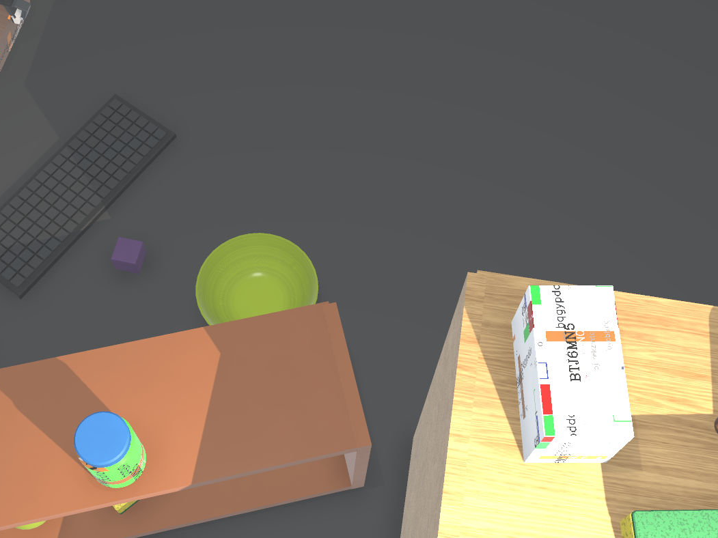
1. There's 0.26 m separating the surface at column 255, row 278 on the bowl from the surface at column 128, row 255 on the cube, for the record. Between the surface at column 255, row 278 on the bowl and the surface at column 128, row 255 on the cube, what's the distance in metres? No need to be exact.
0.26 m
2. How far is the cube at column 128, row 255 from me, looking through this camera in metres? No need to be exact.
Roughly 1.97 m
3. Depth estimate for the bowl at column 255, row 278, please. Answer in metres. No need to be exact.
Roughly 2.01 m
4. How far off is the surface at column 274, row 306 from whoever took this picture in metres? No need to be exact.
Roughly 1.98 m
